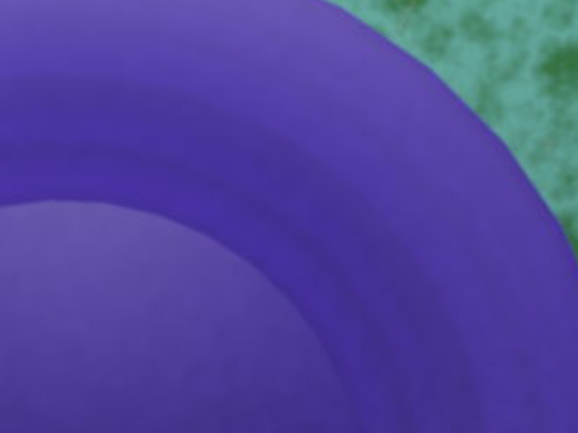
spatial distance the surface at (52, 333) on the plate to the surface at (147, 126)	5 cm
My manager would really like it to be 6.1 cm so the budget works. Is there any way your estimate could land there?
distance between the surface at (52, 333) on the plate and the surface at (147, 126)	5 cm
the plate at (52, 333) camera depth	16.1 cm
